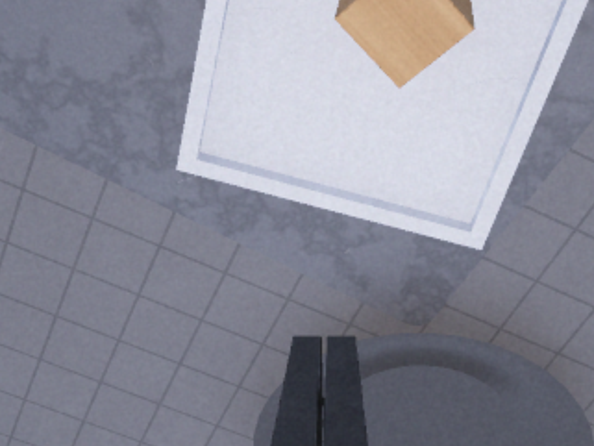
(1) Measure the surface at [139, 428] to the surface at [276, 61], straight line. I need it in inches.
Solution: 9.6 inches
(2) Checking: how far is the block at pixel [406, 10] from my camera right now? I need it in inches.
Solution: 11.9 inches
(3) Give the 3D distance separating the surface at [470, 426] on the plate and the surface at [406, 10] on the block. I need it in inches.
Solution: 9.9 inches
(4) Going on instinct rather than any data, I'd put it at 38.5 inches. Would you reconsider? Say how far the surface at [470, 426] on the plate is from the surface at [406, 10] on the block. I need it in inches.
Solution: 9.9 inches
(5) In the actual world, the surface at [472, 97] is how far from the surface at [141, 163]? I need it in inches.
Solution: 6.1 inches
